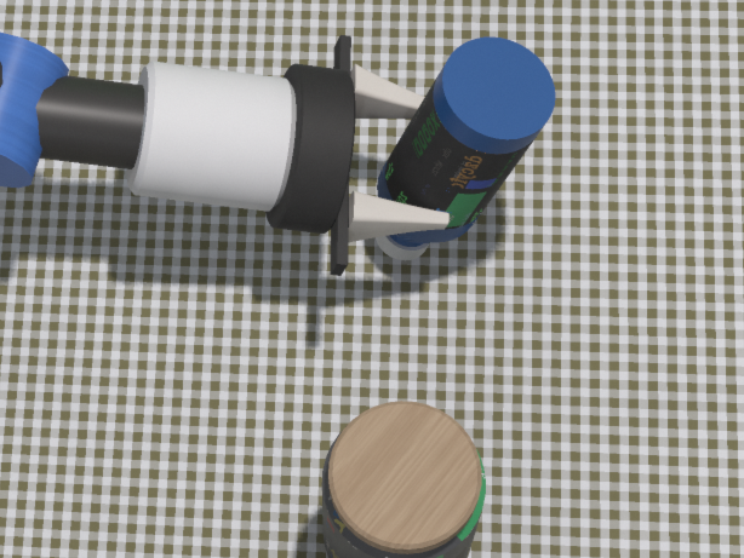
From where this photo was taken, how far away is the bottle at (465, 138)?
103.9 centimetres
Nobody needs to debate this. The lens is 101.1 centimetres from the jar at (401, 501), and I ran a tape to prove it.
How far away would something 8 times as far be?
808.8 centimetres
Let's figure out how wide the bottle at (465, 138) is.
5.4 centimetres
